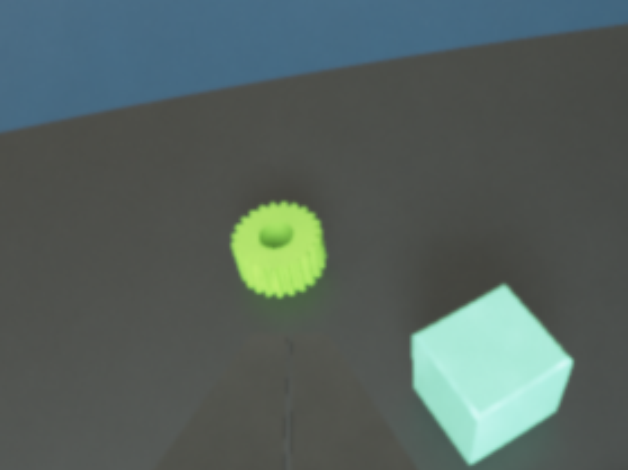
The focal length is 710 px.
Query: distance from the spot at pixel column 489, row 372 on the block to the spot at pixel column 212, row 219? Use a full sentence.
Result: The straight-line distance between the spot at pixel column 489, row 372 on the block and the spot at pixel column 212, row 219 is 16.7 cm.
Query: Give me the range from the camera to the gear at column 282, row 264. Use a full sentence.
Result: The gear at column 282, row 264 has a depth from the camera of 29.7 cm.
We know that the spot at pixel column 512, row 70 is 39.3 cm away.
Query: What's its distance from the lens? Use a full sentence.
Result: In camera coordinates, the spot at pixel column 512, row 70 has a depth of 39.3 cm.
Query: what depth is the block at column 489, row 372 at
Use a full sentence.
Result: The block at column 489, row 372 sits 22.8 cm from the camera.
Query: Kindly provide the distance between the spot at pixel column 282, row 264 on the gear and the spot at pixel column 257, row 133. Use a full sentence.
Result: The vector from the spot at pixel column 282, row 264 on the gear to the spot at pixel column 257, row 133 has a length of 11.1 cm.
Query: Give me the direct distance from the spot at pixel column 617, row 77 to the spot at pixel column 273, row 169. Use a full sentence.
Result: The direct distance between the spot at pixel column 617, row 77 and the spot at pixel column 273, row 169 works out to 20.5 cm.
